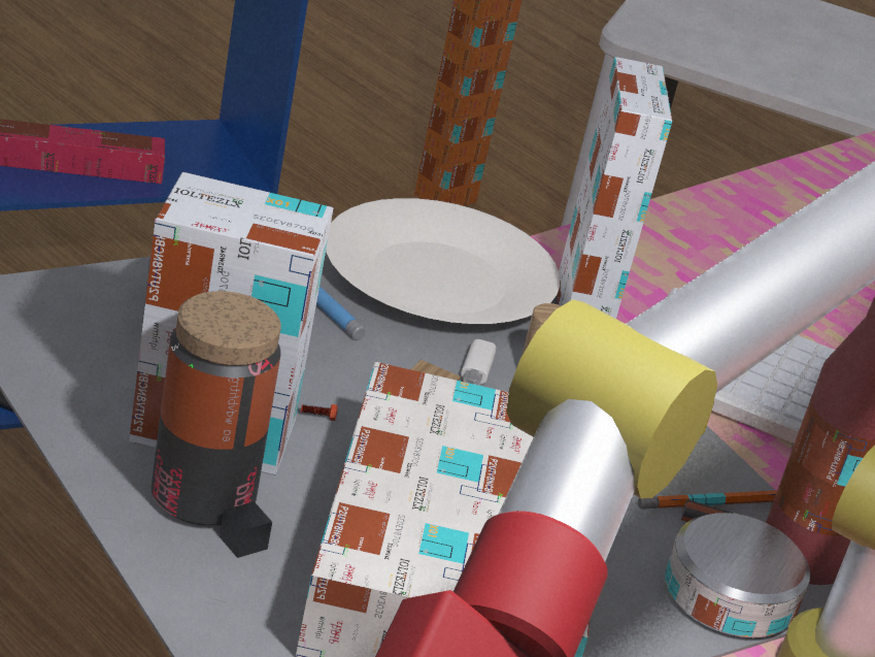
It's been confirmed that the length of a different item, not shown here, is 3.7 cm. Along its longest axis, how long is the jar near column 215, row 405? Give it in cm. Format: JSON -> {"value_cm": 13.8}
